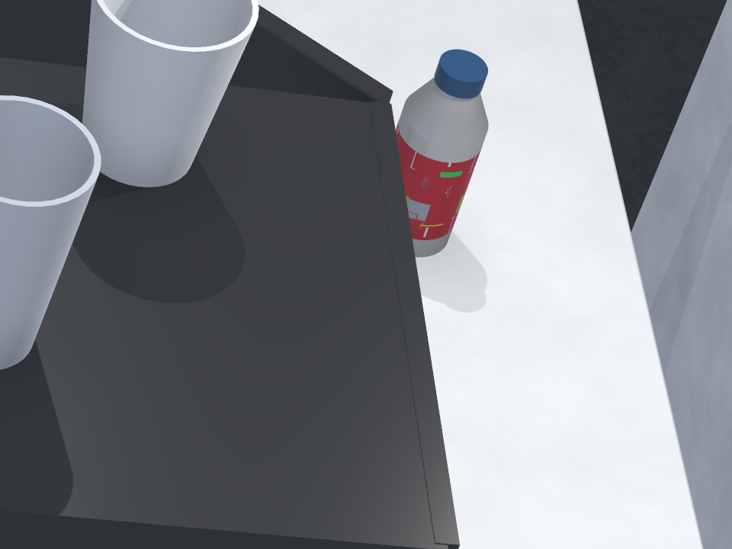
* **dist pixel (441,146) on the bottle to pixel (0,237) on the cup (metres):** 0.58
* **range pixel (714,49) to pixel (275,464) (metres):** 1.03
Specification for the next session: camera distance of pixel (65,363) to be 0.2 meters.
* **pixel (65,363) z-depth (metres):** 1.38
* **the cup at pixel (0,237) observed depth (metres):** 1.3
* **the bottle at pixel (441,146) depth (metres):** 1.84
